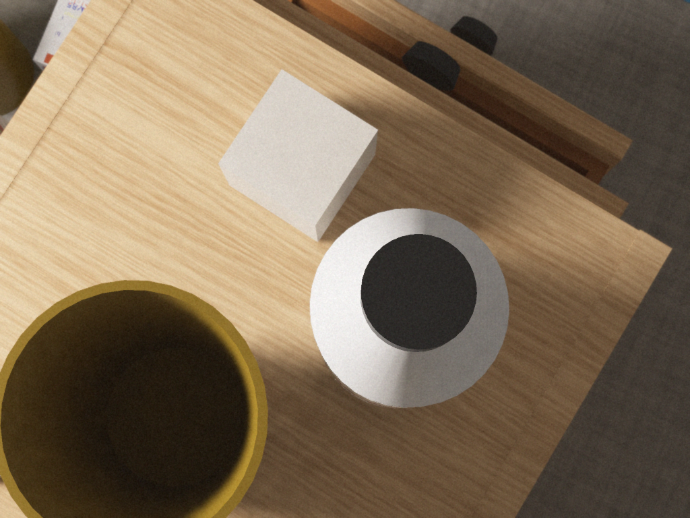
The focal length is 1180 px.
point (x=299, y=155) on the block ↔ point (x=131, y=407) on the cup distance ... 0.115 meters.
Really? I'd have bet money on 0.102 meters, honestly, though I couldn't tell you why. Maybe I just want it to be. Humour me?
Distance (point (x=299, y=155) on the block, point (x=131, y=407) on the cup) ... 0.115 meters.
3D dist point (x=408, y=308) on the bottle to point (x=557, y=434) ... 0.164 meters.
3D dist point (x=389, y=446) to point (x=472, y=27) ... 0.295 meters.
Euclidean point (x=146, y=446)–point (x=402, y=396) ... 0.139 meters.
